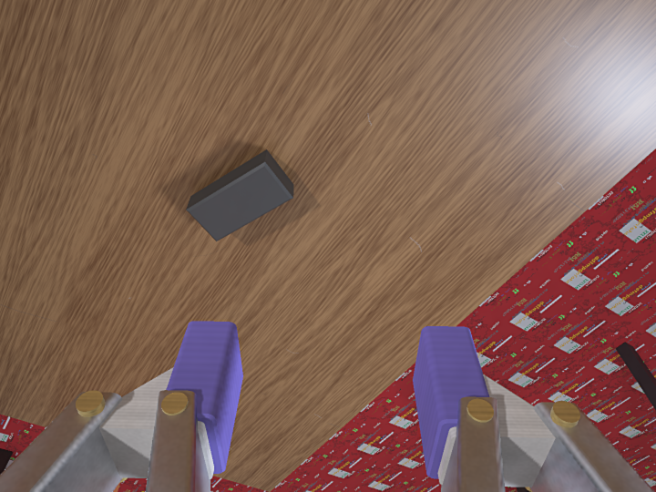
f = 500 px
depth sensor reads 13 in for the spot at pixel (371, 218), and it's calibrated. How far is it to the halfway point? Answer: That comes to 6.5 in.
